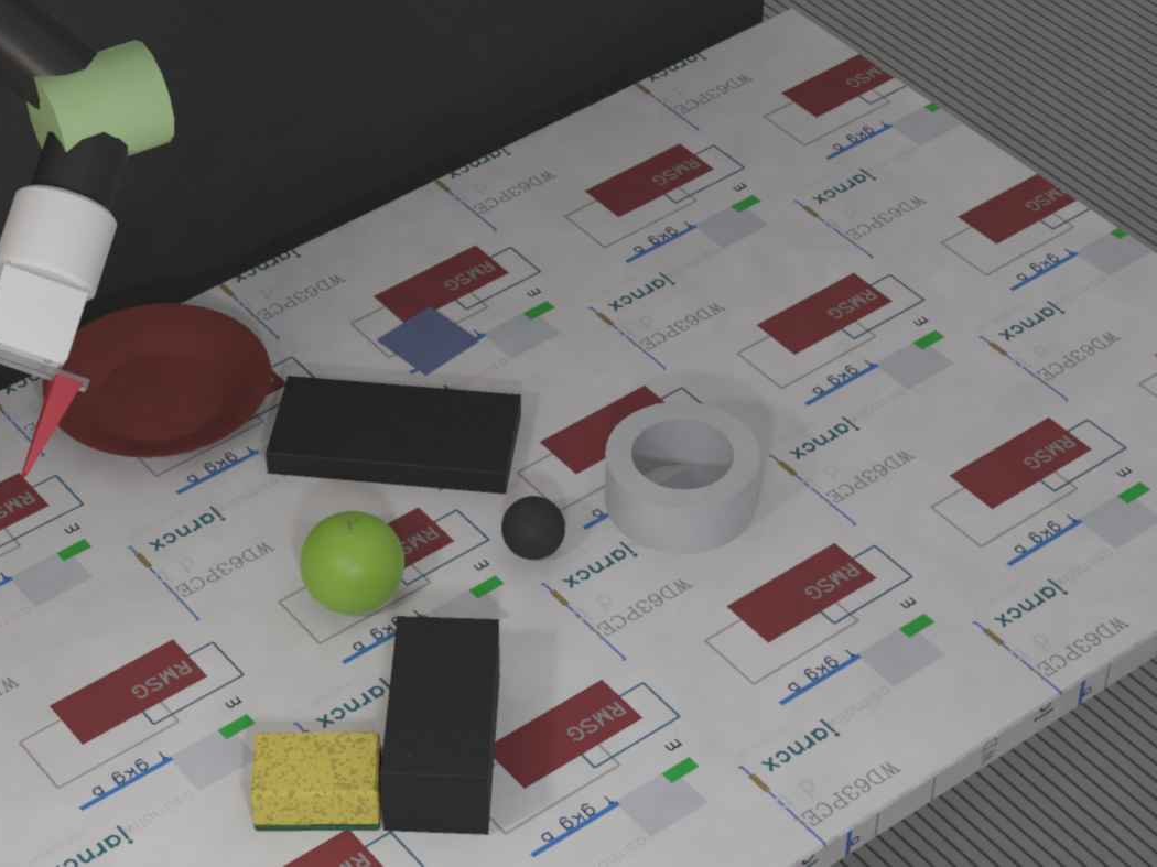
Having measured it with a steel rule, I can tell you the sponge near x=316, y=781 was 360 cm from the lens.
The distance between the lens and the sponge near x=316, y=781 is 360 cm.
